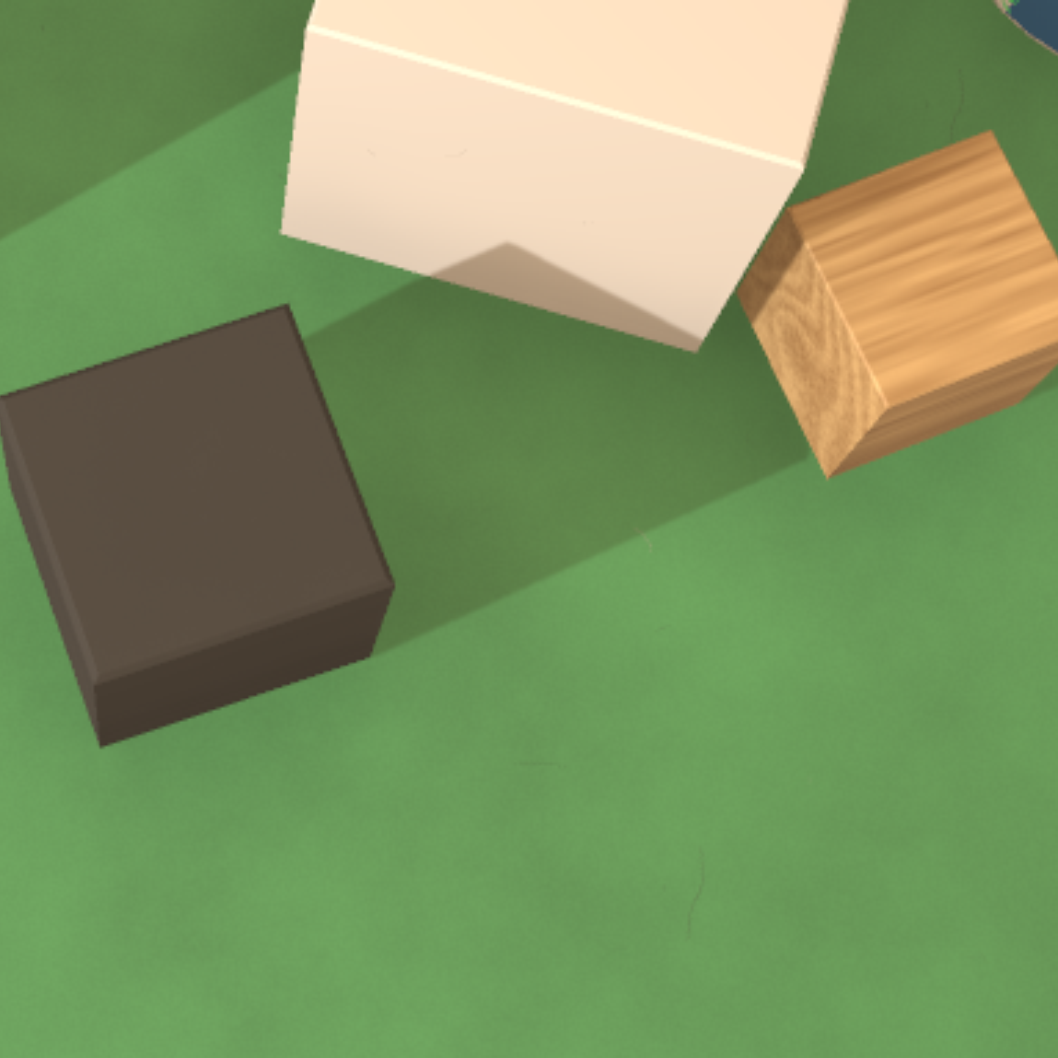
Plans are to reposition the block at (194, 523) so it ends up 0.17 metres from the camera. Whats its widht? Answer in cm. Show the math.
Depth ≈ 43.4 cm
Opposite edges: (42, 574), (351, 471)
Size in pixels = √((351 - 42)² + (574 - 471)²) = 326 px
Focal length ≈ 2500 px
True size = depth · size in pixels / focal length = 43.4 · 326 / 2500 = 5.7 cm
